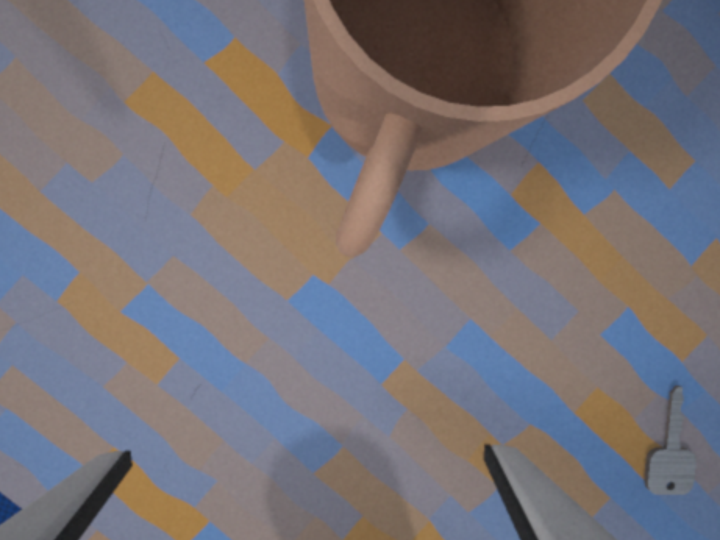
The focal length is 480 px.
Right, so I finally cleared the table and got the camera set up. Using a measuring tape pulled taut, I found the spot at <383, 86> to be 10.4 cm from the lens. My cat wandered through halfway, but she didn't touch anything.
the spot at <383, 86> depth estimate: 10.4 cm.
